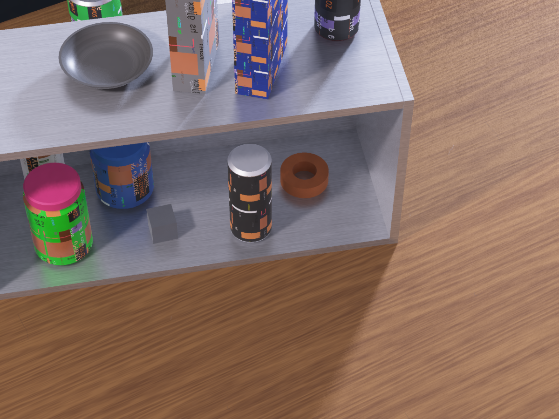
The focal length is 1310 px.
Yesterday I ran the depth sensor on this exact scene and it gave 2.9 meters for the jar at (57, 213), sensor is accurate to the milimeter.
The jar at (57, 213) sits 2.9 meters from the camera.
